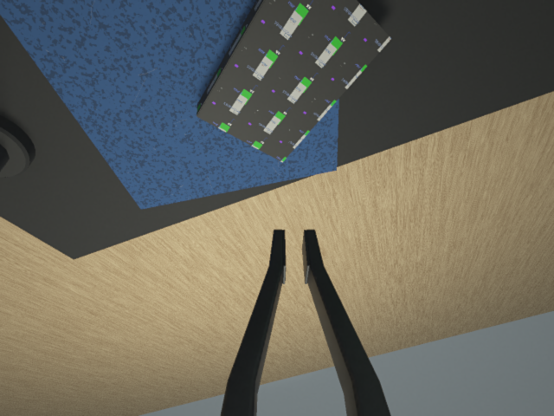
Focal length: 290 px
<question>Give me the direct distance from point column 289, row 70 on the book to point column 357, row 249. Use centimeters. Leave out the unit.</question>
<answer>176.7</answer>
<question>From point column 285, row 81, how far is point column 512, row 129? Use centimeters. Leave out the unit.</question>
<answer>155.2</answer>
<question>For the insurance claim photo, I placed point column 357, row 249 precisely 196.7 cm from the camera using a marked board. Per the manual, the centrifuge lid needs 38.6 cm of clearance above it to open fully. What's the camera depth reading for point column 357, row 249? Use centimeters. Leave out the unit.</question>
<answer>196.7</answer>
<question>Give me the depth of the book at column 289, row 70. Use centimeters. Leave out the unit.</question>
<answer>32.3</answer>
